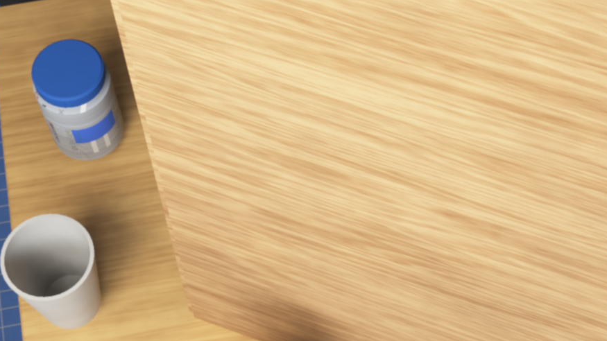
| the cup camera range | 886 mm |
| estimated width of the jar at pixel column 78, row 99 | 63 mm |
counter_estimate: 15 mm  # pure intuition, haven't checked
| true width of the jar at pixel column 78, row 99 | 63 mm |
